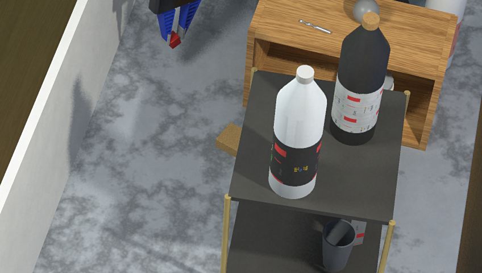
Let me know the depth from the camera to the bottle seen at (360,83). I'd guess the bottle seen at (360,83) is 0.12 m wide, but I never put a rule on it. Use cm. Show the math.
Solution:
True size ≈ 8.7 cm
Edge pixels: (337, 74), (384, 83)
Size in the image = √((384 - 337)² + (83 - 74)²) = 48 px
Focal length ≈ 1340 px
Distance from the camera = focal length · true size / size in the image = 1340 · 8.7 / 48 = 242.9 cm
